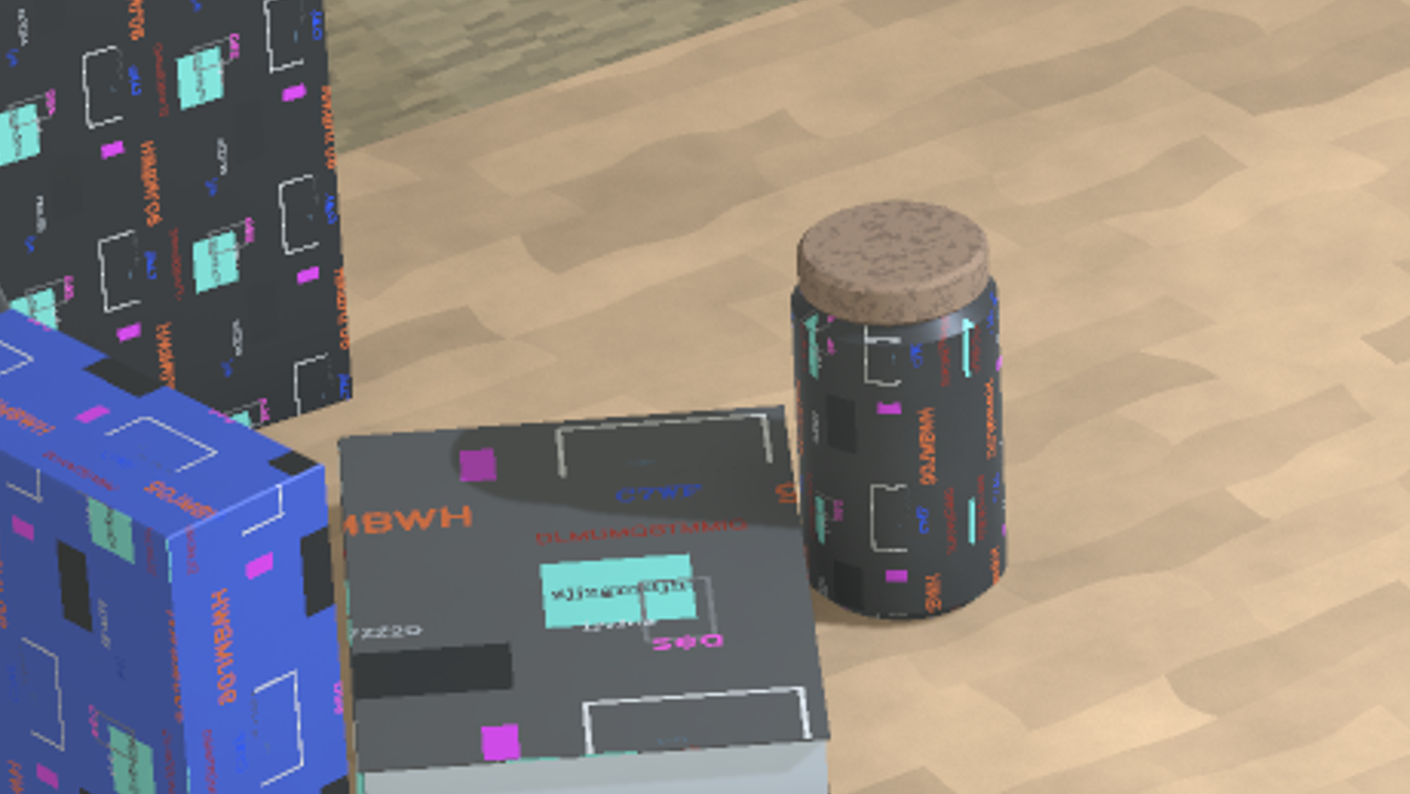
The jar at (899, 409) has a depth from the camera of 3.08 metres.
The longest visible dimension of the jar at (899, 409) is 0.14 metres.
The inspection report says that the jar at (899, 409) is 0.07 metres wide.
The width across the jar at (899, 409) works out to 0.07 metres.
